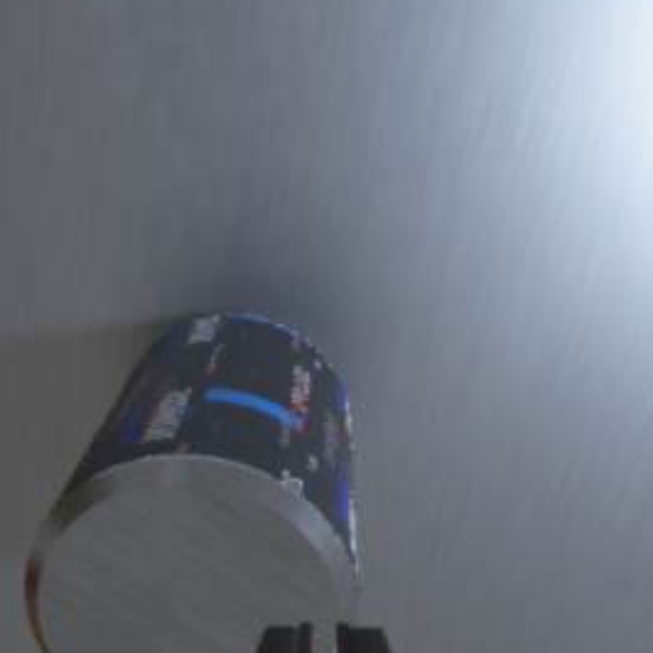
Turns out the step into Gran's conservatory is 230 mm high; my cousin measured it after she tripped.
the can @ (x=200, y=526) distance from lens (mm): 188
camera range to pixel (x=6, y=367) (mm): 296
